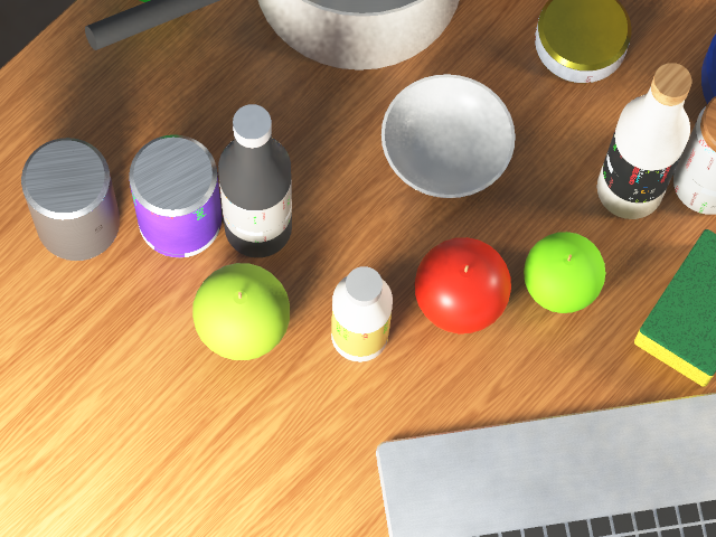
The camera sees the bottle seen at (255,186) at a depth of 1.7 meters.
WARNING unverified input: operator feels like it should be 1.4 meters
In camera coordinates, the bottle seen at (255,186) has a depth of 1.7 meters.
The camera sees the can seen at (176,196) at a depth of 1.7 meters.
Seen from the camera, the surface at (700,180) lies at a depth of 1.8 meters.
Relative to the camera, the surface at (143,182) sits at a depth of 1.7 meters.
